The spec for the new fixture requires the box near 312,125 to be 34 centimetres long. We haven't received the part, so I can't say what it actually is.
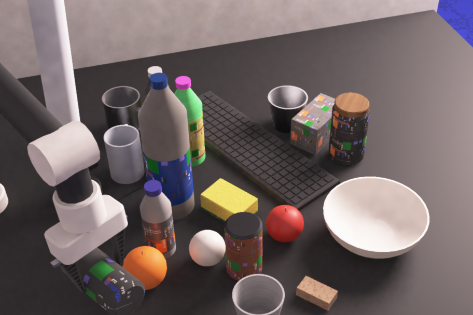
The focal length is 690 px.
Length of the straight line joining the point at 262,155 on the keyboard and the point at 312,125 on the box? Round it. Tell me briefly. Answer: Around 13 centimetres.
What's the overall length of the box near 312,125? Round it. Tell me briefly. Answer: I'd put the box near 312,125 at 12 centimetres.
